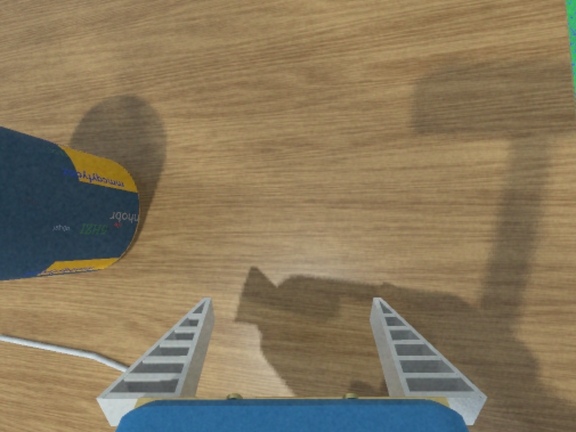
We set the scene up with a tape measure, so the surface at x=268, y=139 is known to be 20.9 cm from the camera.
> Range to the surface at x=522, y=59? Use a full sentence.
In camera coordinates, the surface at x=522, y=59 has a depth of 16.9 cm.
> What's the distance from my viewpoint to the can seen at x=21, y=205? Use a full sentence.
The camera depth at the can seen at x=21, y=205 is 15.3 cm.
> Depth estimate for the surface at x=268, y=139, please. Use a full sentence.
Along the camera's viewing axis, the surface at x=268, y=139 is 20.9 cm out.
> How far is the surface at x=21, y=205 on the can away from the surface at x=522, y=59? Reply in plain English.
Straight-line distance, the surface at x=21, y=205 on the can to the surface at x=522, y=59: 27.8 cm.
